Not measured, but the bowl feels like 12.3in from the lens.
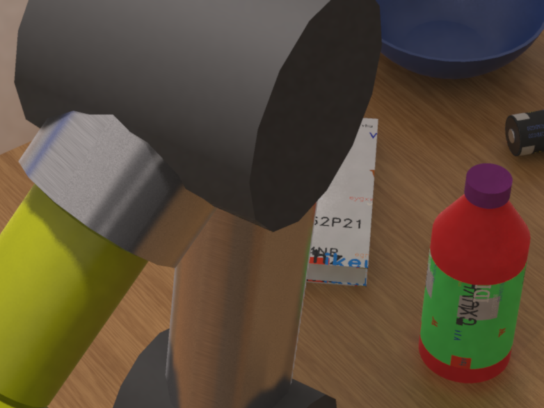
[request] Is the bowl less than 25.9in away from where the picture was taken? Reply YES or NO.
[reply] NO
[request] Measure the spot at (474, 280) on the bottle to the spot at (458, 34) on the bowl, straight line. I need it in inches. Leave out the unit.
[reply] 16.2
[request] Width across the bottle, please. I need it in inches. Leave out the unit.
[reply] 2.5
